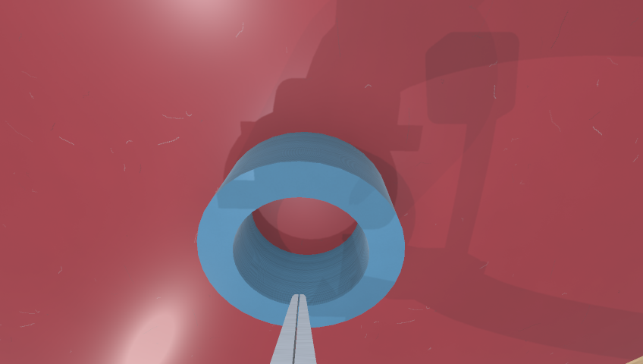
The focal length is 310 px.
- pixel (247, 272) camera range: 18.5 cm
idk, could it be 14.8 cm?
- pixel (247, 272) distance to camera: 18.5 cm
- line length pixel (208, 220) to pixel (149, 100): 8.3 cm
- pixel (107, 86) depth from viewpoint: 17.8 cm
